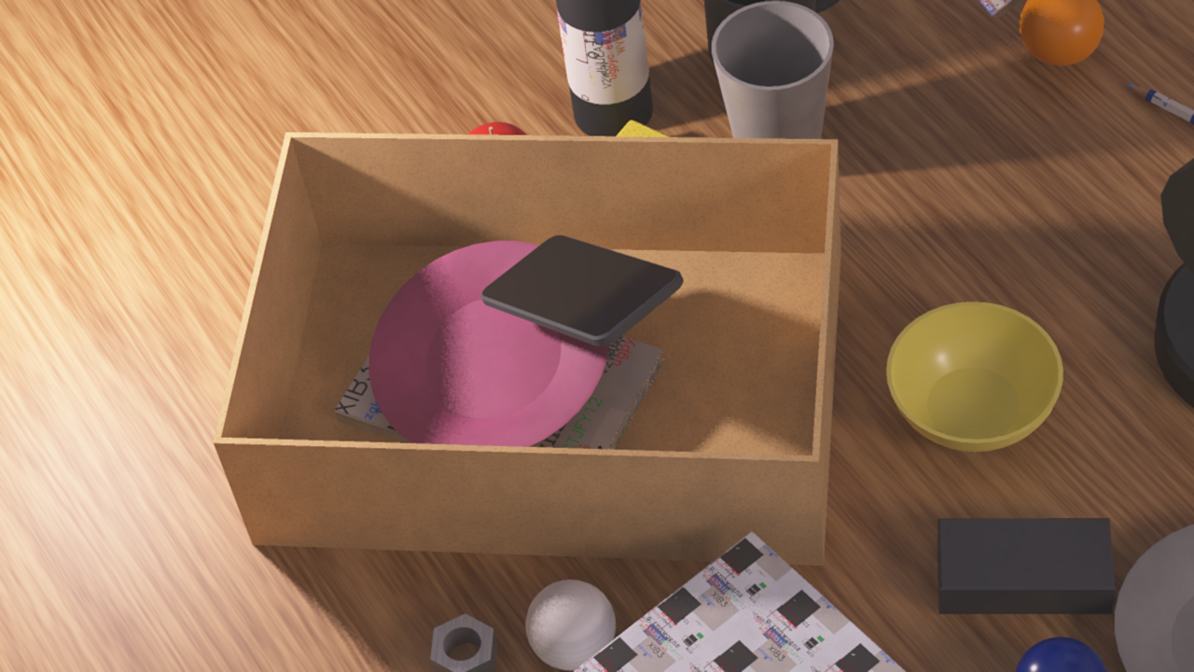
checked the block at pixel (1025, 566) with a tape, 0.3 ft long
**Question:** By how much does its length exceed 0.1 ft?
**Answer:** 0.2 ft.

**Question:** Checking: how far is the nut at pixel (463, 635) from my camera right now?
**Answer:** 4.4 ft.

